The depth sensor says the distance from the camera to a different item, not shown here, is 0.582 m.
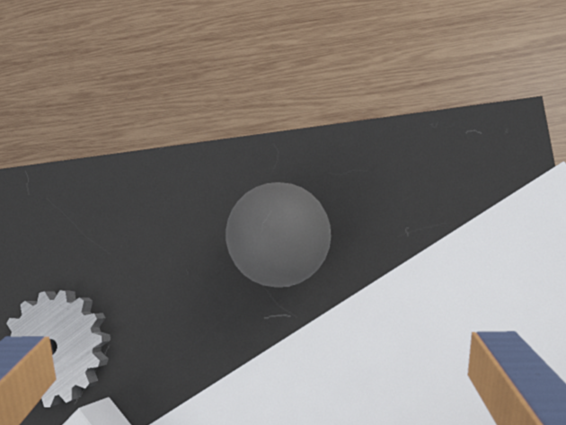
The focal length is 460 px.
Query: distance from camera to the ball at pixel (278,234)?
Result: ~0.18 m.
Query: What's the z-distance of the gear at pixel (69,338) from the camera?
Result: ~0.229 m.
